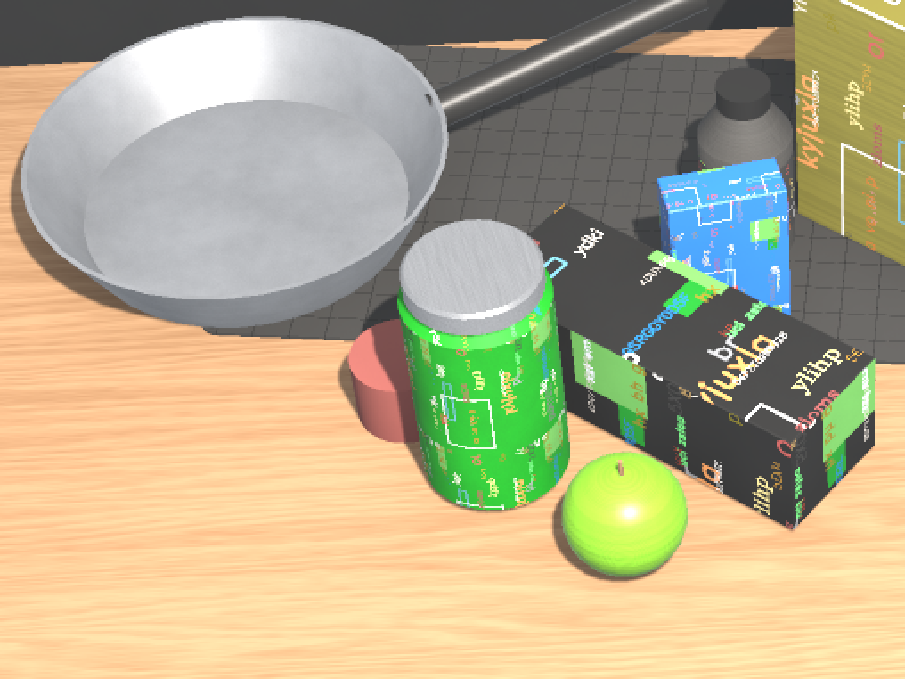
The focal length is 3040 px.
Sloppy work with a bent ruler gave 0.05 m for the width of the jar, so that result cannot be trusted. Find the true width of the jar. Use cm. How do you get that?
Depth ~ 153.2 cm
Edges: (410, 376), (558, 353)
Size in the image = sqrt((558 - 410)**2 + (376 - 353)**2) = 150 px
True size = depth * size in the image / focal length = 153.2 * 150 / 3040 = 7.6 cm
